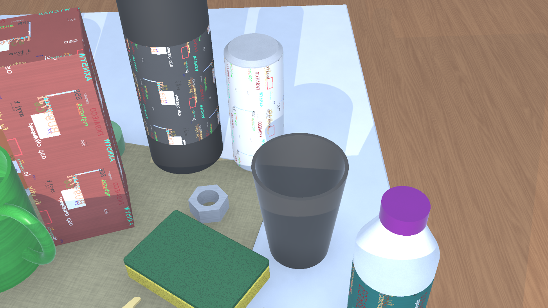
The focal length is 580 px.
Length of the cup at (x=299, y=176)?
0.114 m
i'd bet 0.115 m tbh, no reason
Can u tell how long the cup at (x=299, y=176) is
0.114 m
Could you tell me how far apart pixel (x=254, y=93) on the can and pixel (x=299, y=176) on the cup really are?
0.084 m
